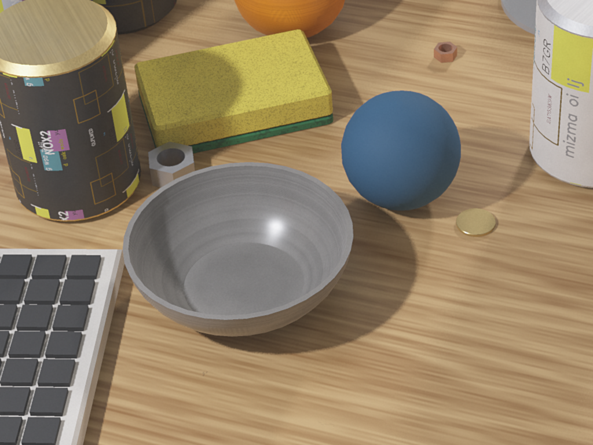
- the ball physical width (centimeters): 7
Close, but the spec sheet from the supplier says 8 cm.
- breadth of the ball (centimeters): 8
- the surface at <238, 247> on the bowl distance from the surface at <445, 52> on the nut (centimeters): 26
